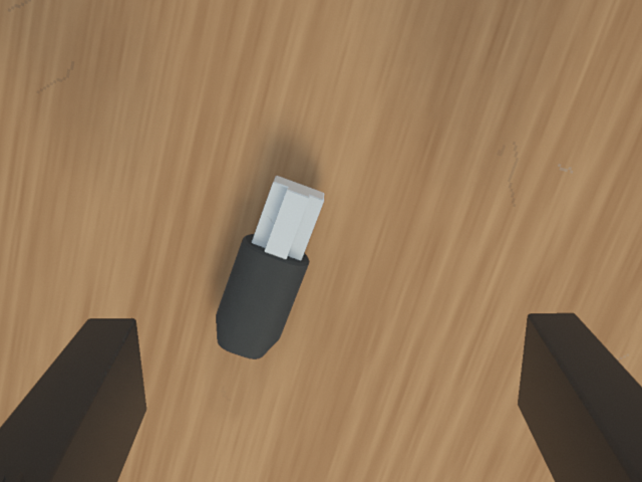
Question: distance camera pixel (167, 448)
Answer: 6.9 inches

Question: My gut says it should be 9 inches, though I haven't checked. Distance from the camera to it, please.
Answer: 6.9 inches

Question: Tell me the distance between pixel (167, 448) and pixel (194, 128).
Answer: 3.3 inches

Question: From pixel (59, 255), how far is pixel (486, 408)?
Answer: 4.4 inches

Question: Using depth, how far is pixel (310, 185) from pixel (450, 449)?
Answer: 3.1 inches

